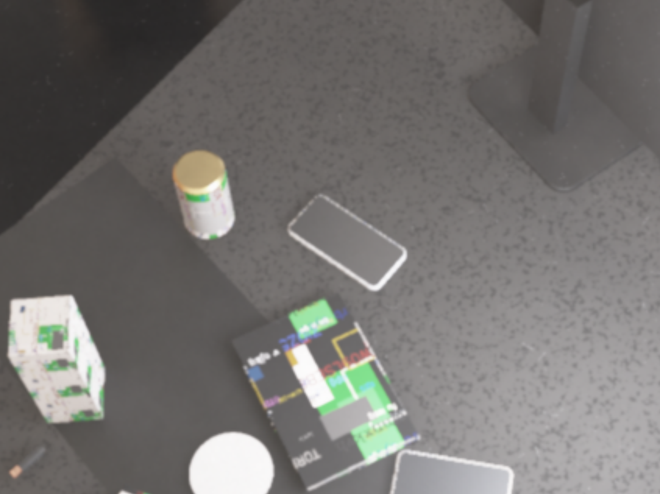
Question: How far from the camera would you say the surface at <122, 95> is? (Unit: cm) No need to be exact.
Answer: 304

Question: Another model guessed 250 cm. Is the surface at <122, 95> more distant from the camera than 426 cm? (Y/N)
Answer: N.

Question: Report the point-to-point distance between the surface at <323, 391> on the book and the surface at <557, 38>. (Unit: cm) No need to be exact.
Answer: 53

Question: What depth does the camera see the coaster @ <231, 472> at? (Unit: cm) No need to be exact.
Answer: 163

